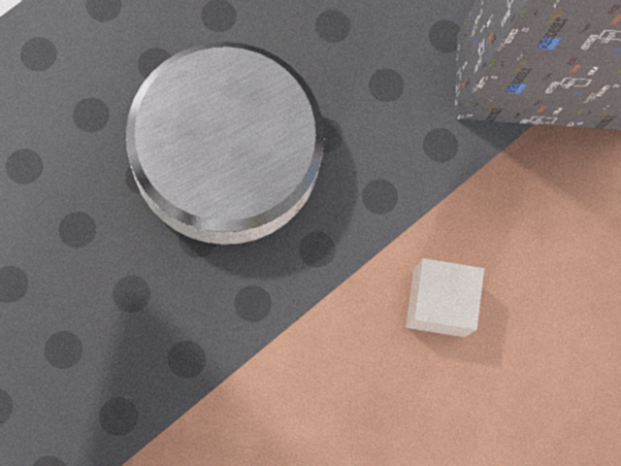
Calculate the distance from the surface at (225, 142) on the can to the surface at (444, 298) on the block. 115 mm.
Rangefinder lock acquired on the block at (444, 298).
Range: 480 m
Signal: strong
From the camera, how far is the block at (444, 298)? About 482 mm, going by the photo. Is 480 m a typo?
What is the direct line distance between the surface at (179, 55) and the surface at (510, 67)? 142 mm.
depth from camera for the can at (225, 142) 482 mm.
